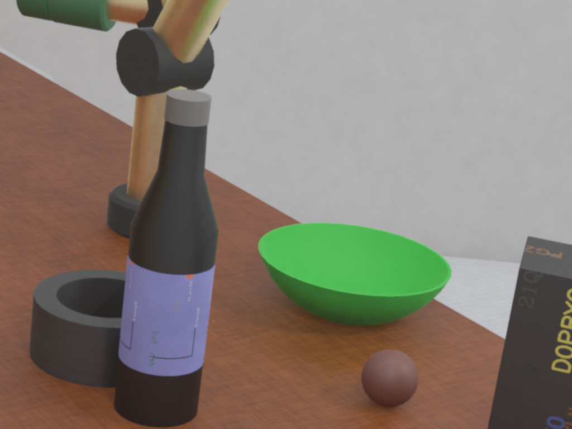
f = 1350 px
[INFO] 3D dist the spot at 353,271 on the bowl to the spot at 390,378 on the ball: 25.6 centimeters
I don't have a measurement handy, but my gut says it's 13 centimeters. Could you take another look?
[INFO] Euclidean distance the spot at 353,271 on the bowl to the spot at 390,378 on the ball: 25.6 centimeters
